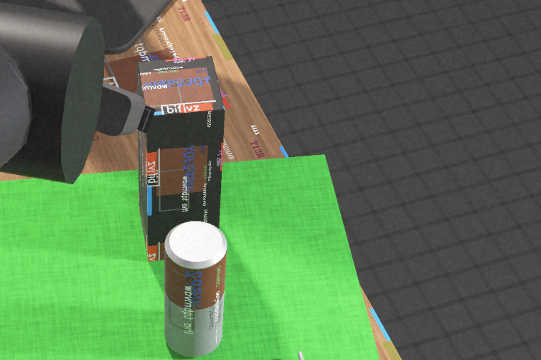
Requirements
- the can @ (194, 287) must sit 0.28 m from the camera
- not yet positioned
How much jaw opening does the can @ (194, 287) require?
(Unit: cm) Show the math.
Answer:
Depth ≈ 122.8 cm
Edge pixels: (164, 289), (224, 289)
Size in the image = 224 - 164 = 60 px
Focal length ≈ 1420 px
Actual size = depth · size in the image / focal length = 122.8 · 60 / 1420 = 5.2 cm
